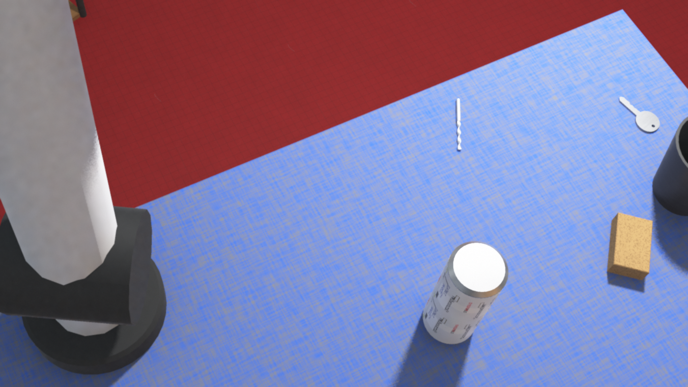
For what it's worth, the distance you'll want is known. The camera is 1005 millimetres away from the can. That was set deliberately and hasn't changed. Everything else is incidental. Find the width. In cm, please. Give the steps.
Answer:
Distance ≈ 100.5 cm (given)
Edge pixels: (440, 276), (488, 309)
Size in pixels = √((488 − 440)² + (309 − 276)²) = 58 px
Focal length ≈ 880 px
True size = distance × size in pixels / focal length = 100.5 × 58 / 880 = 6.6 cm
